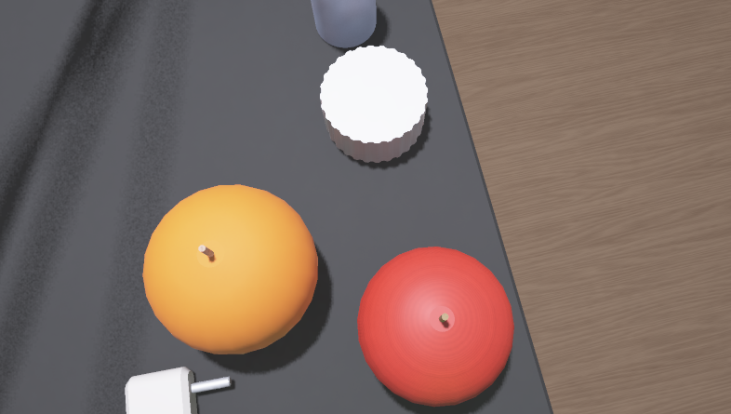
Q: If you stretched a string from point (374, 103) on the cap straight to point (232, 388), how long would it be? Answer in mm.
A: 151 mm
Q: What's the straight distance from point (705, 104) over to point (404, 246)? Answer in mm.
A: 1037 mm
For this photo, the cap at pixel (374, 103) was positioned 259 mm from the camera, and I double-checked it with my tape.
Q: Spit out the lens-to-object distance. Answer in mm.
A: 259 mm
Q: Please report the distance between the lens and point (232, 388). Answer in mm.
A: 251 mm
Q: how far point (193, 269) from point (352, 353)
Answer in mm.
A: 90 mm
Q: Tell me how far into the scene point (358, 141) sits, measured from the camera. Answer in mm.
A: 256 mm
